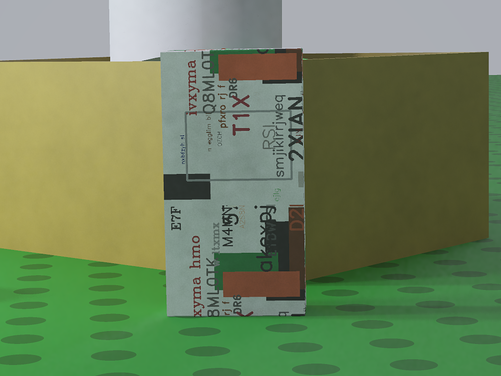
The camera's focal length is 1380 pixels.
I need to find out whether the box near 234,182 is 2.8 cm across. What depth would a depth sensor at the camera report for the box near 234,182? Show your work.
True span: about 9.4 cm
Edge pixels: (163, 183), (303, 181)
Span in pixels = sqrt((303 - 163)^2 + (183 - 181)^2) = 140 px
Distance = focal length * true span / span in pixels = 1380 * 9.4 / 140 = 92.7 cm
